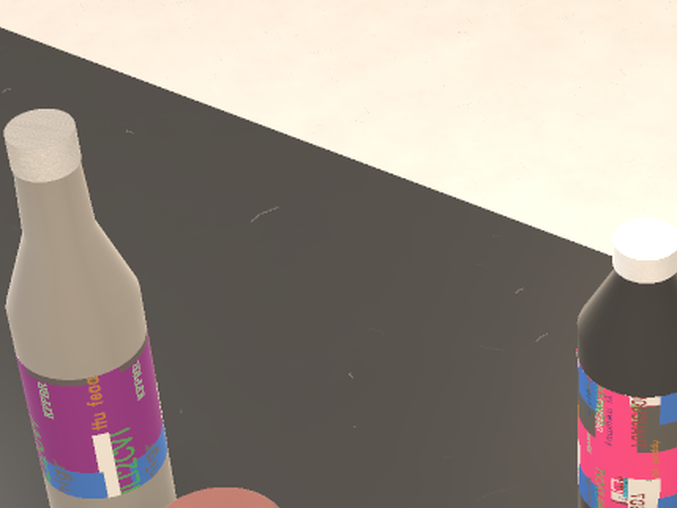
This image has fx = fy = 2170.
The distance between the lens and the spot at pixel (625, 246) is 94.5 centimetres.
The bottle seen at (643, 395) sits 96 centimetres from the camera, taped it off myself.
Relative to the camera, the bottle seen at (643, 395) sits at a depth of 96 centimetres.
